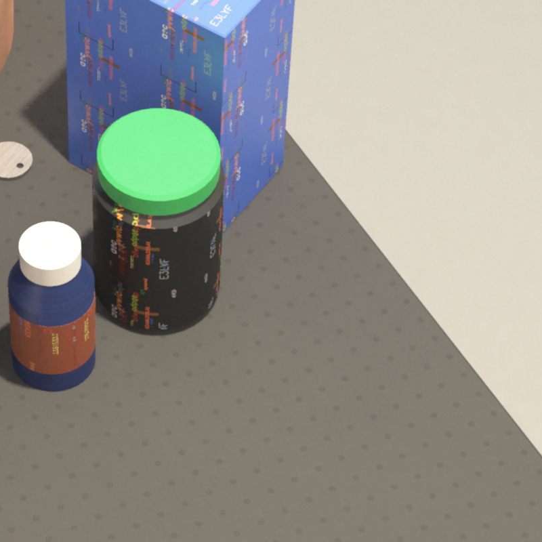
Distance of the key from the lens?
1.39 metres.
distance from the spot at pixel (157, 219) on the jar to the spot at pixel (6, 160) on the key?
0.17 metres.
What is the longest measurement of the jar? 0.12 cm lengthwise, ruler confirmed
It looks closer to 0.12 metres, so I'd double-check that 0.12 cm.
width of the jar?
0.06 metres.
